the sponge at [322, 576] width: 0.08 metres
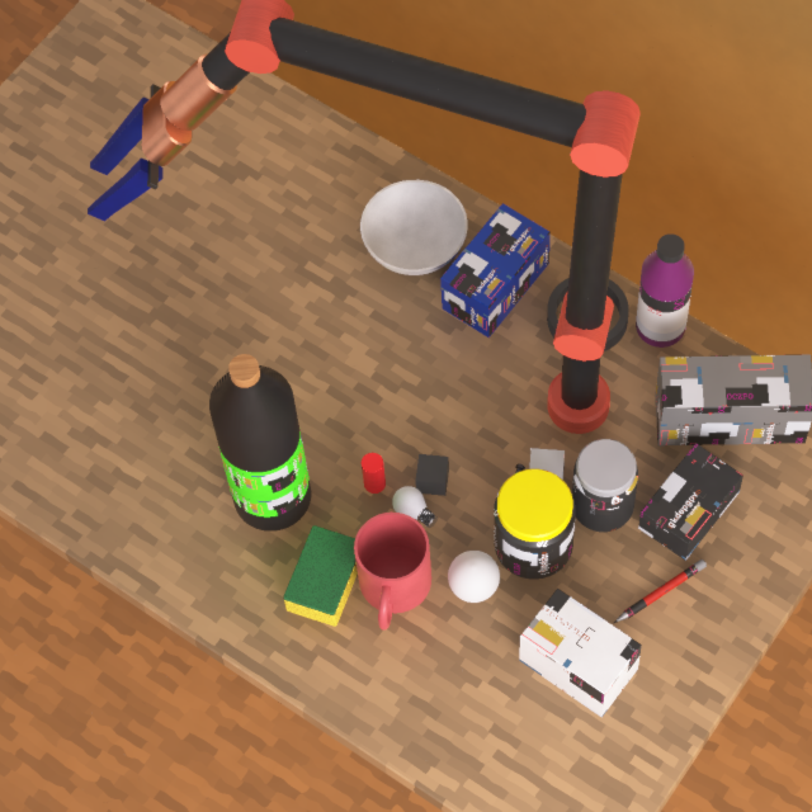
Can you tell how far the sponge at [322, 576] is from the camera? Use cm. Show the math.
True span = 8.0 cm (as stated)
Edges: (297, 565), (351, 586)
Apparent span = √((351 − 297)² + (586 − 565)²) = 58 px
Focal length ≈ 2250 px
Distance = focal length × true span / apparent span = 2250 × 8.0 / 58 = 310.3 cm
